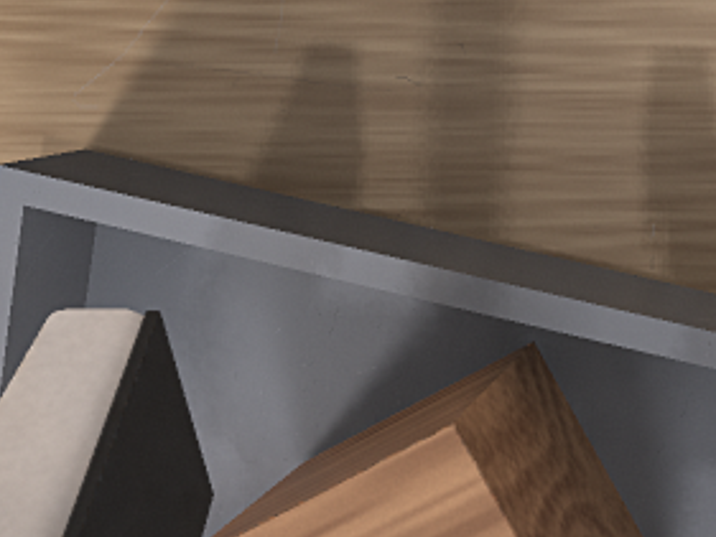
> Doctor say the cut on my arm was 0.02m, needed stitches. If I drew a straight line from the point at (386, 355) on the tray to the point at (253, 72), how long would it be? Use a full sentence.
Measured point to point, the point at (386, 355) on the tray and the point at (253, 72) are 0.063m apart.
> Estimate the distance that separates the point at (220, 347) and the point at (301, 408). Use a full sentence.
As the crow flies, the point at (220, 347) to the point at (301, 408) is 0.021m.
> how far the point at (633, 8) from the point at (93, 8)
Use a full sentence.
From the point at (633, 8) to the point at (93, 8) it is 0.113m.
